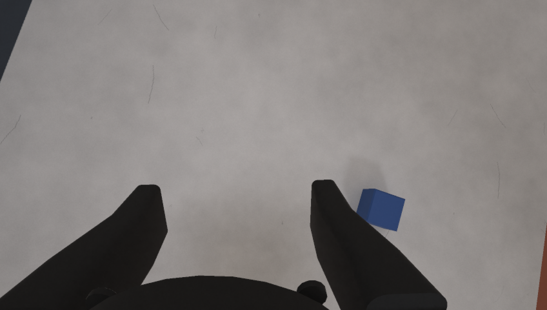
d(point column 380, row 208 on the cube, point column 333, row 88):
0.12m
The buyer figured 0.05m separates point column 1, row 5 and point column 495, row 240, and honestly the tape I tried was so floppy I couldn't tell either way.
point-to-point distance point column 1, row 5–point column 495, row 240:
0.68m
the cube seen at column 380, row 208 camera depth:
0.28m
